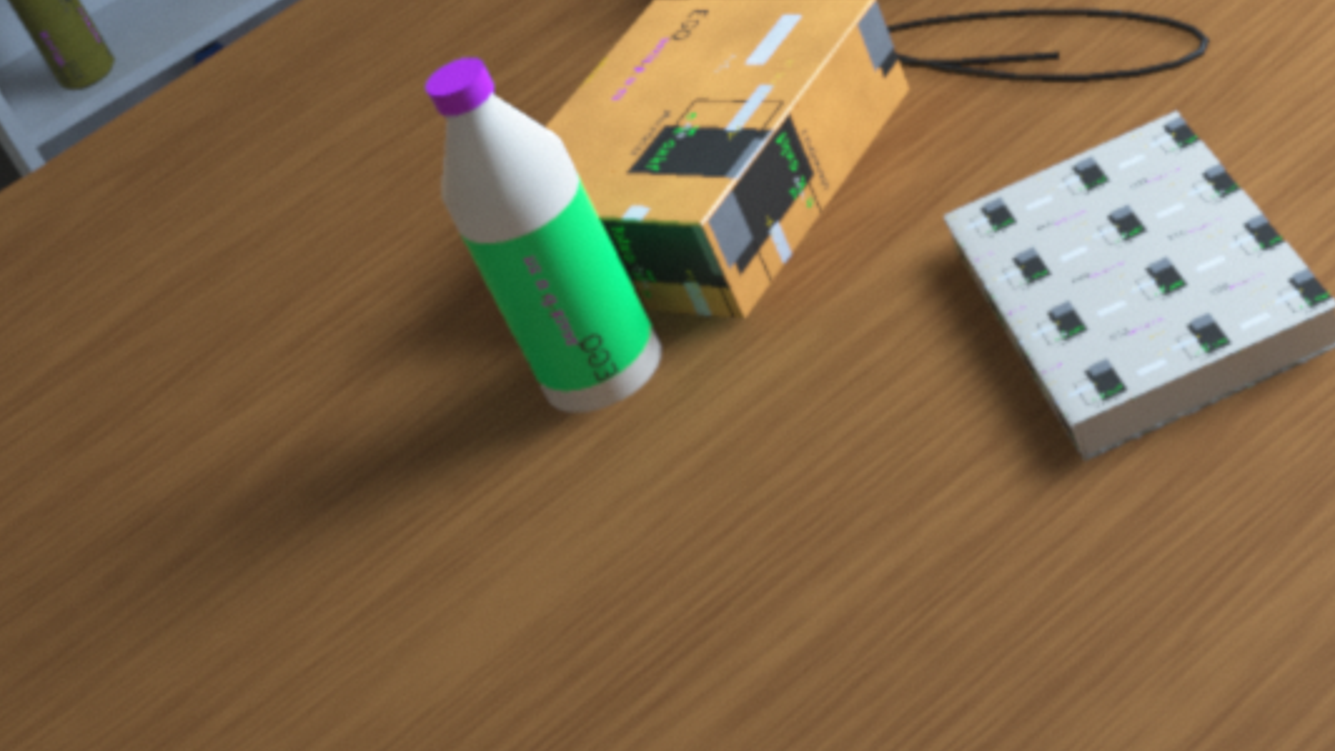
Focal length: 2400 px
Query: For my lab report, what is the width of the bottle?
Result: 6.2 cm.
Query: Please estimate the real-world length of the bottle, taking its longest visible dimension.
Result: 20 cm.
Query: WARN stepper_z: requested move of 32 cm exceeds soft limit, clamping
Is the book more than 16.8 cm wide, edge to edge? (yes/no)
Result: No.
